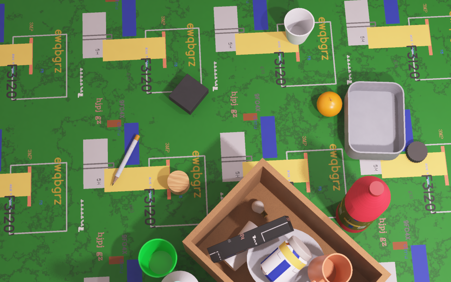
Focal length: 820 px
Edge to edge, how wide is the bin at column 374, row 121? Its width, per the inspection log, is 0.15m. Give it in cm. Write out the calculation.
Real size = 15.0 cm (your figure)
So the width is 15.0 cm.
